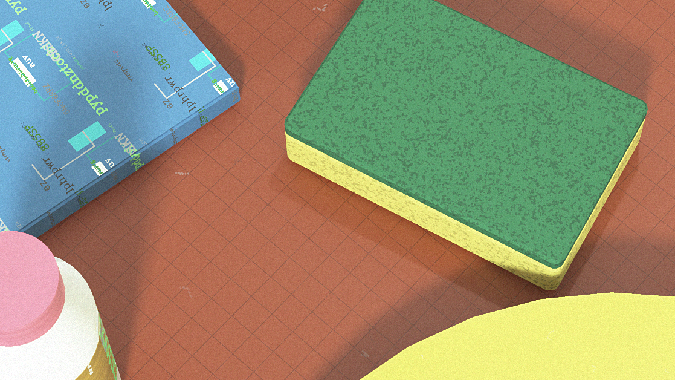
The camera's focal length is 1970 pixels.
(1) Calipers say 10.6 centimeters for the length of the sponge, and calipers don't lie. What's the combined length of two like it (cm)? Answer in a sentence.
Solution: It works out to 21.2cm.
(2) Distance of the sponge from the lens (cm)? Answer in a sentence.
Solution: The distance between the lens and the sponge is 65.5cm.
